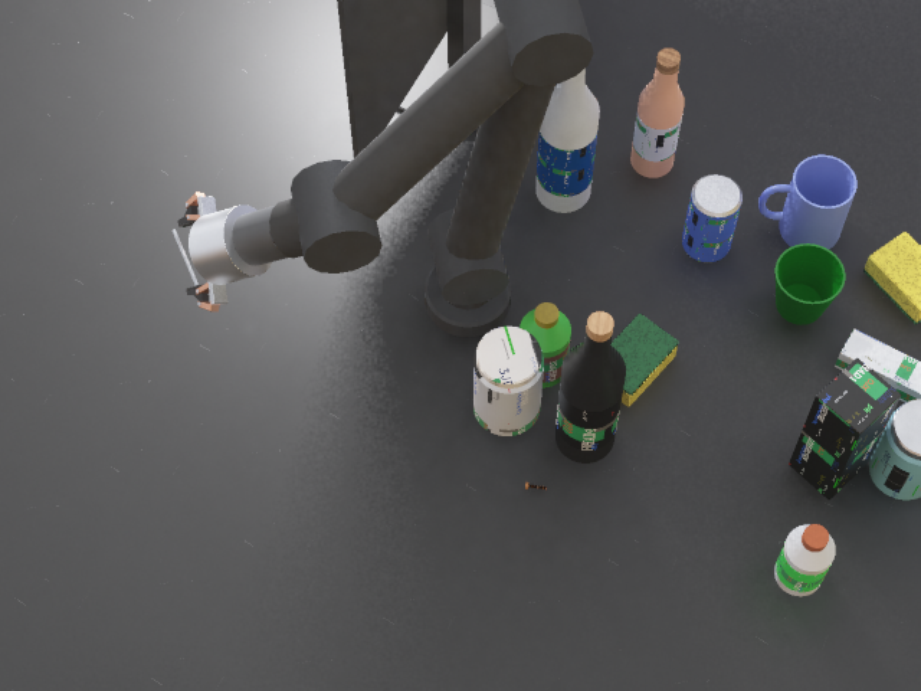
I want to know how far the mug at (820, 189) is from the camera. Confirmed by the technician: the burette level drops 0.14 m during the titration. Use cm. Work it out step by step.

Actual size: about 12.2 cm
Edge pixels: (781, 232), (852, 173)
Apparent size = sqrt((852 - 781)^2 + (232 - 173)^2) = 92 px
Focal length: about 1720 px
Depth = focal length * actual size / apparent size = 1720 * 12.2 / 92 = 228.1 cm
